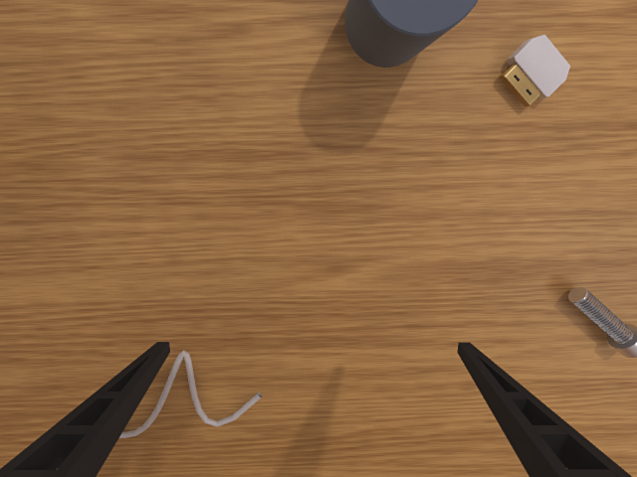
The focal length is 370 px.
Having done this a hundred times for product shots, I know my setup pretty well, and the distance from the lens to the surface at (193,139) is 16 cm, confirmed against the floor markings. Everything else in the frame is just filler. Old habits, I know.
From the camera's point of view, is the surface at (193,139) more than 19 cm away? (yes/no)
No

